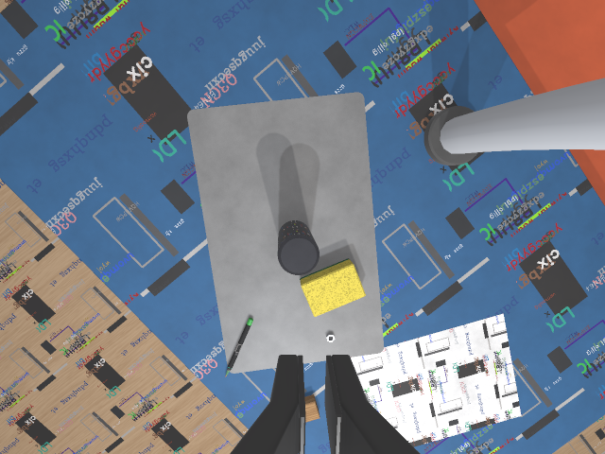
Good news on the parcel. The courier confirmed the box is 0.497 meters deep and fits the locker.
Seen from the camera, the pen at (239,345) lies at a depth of 0.58 meters.
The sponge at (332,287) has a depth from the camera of 0.544 meters.
